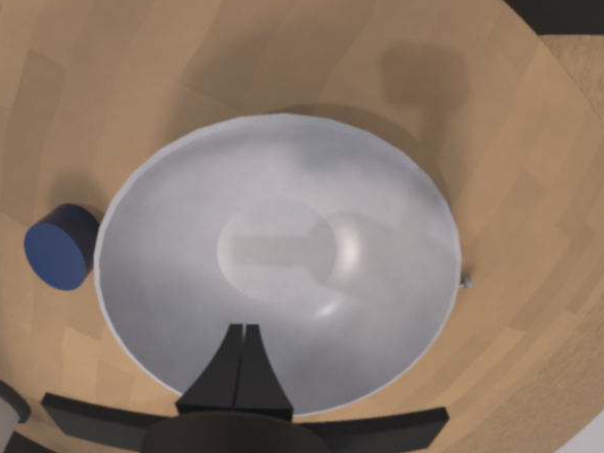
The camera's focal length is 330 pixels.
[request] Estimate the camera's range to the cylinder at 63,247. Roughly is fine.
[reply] 16 centimeters
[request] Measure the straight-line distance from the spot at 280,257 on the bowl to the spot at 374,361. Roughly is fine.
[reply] 9 centimeters
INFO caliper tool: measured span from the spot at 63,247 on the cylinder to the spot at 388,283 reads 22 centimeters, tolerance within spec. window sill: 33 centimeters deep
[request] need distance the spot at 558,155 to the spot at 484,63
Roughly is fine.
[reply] 11 centimeters
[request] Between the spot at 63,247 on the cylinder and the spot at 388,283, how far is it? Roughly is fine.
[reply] 22 centimeters
